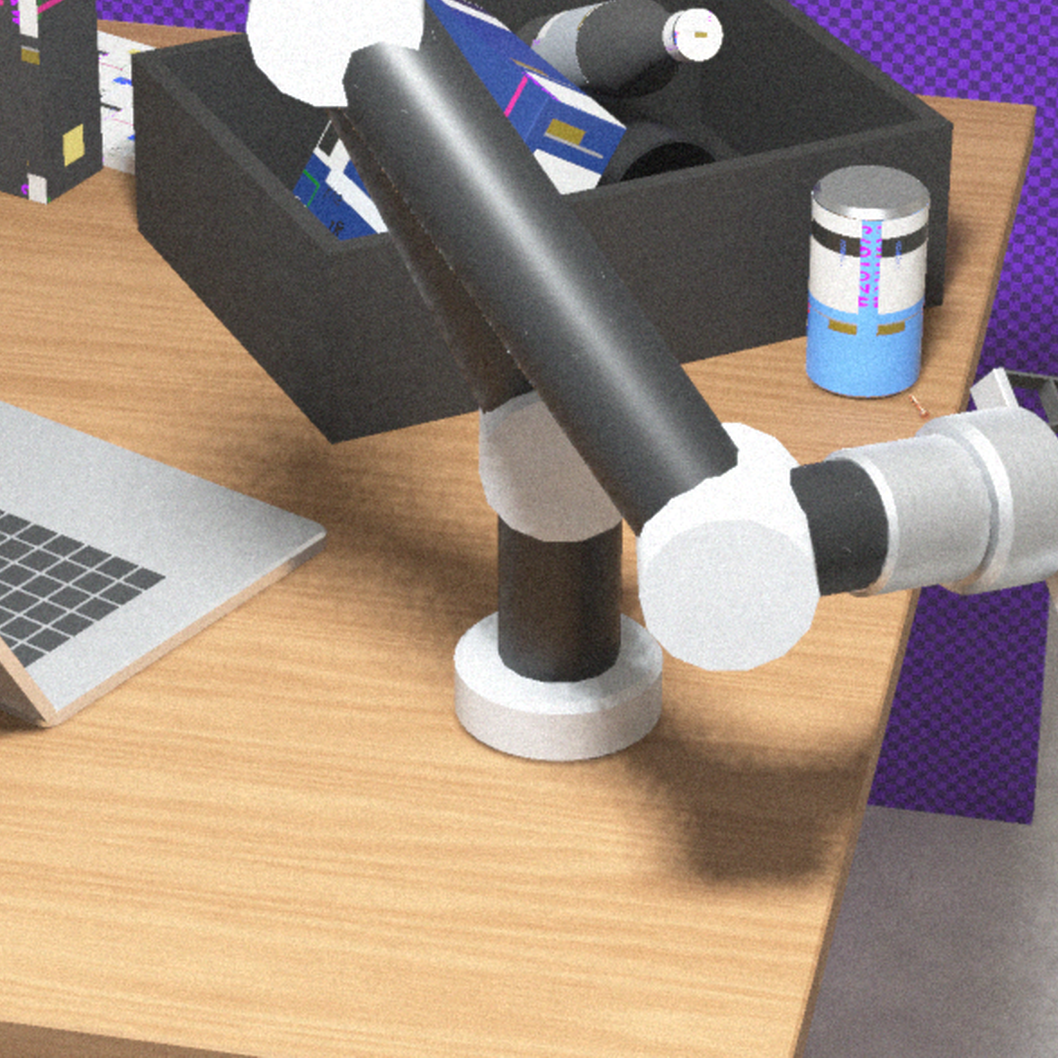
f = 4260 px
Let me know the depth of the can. The camera is 241 centimeters from the can.
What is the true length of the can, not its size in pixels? Roughly 13 centimeters.
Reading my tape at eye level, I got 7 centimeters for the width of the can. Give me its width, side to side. I'll go with the given 7 centimeters.
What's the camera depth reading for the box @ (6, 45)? Depth: 283 centimeters.
